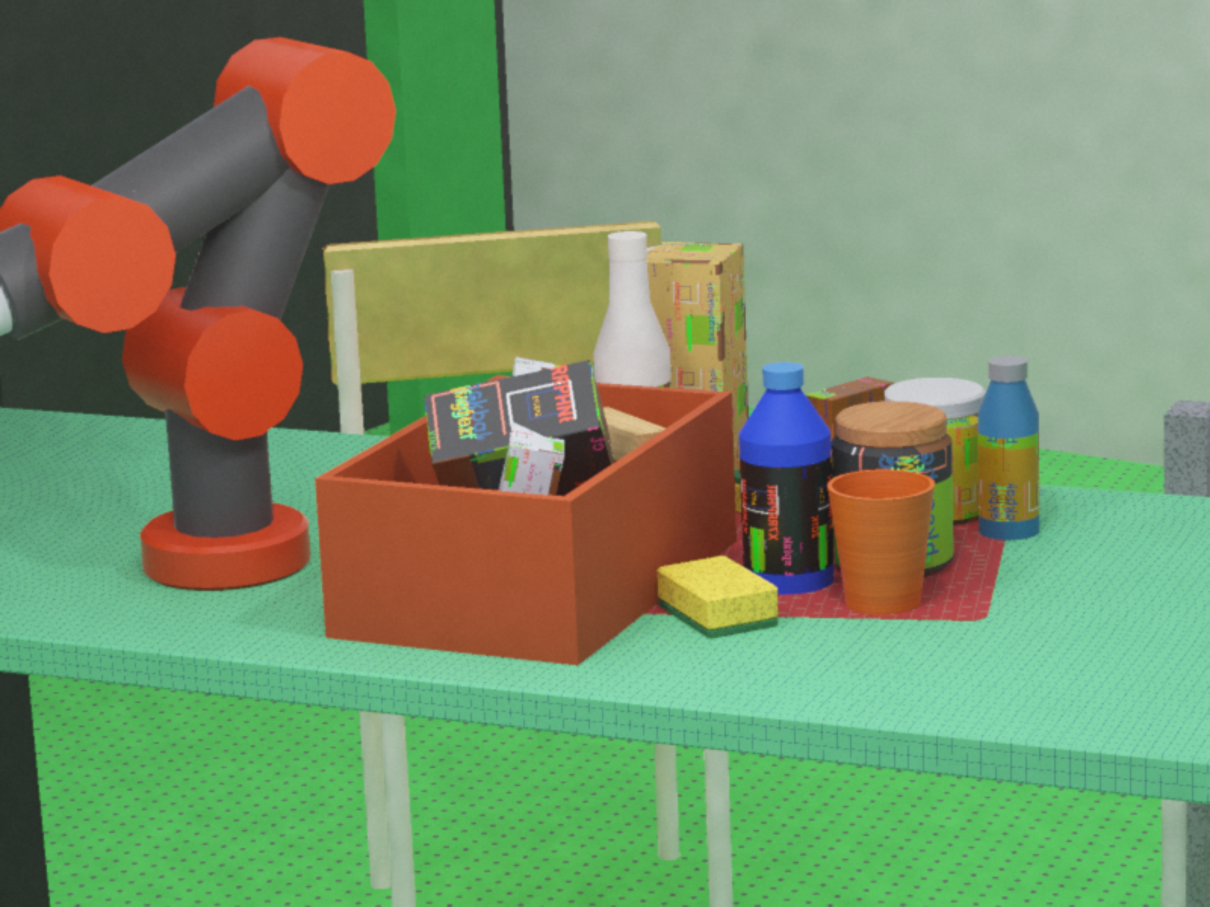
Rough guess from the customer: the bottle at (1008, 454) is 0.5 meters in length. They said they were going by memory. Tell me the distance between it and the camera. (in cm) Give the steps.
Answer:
Real size ≈ 14.2 cm
Edges: (1008, 355), (1008, 538)
Size in pixels = 538 − 355 = 183 px
Focal length ≈ 3300 px
Depth = focal length × real size / size in pixels = 3300 × 14.2 / 183 = 256.1 cm
